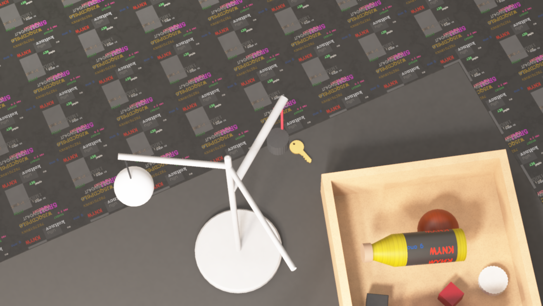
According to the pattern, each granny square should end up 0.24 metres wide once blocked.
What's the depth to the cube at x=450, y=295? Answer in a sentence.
Measured from the camera, the cube at x=450, y=295 is 2.07 metres away.
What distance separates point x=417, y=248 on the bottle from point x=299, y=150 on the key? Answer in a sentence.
The Euclidean distance from point x=417, y=248 on the bottle to point x=299, y=150 on the key measures 0.3 metres.
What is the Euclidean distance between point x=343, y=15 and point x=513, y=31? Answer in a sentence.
Measured in 3D, the distance from point x=343, y=15 to point x=513, y=31 is 0.42 metres.
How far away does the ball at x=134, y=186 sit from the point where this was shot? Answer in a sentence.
The distance from the camera to the ball at x=134, y=186 is 1.85 metres.
